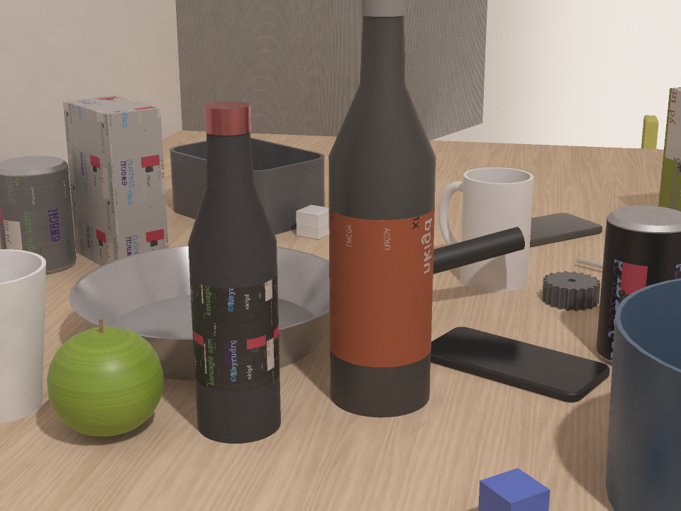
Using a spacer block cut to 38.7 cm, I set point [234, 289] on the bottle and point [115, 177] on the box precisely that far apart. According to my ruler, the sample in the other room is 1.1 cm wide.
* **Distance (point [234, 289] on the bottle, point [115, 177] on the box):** 38.7 cm.
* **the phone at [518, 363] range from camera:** 82.4 cm.
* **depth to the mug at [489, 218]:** 98.2 cm.
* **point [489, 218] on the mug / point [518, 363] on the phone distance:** 19.9 cm.
